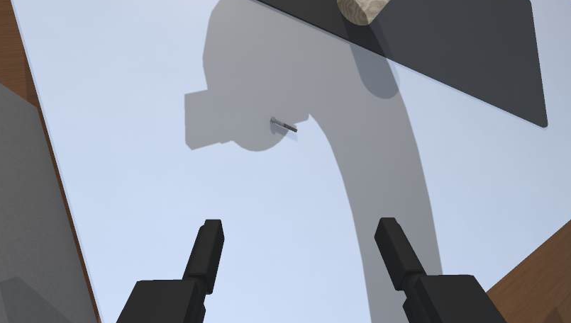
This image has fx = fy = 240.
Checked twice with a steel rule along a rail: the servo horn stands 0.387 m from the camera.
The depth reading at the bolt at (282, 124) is 0.186 m.
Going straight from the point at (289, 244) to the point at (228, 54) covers 0.151 m.
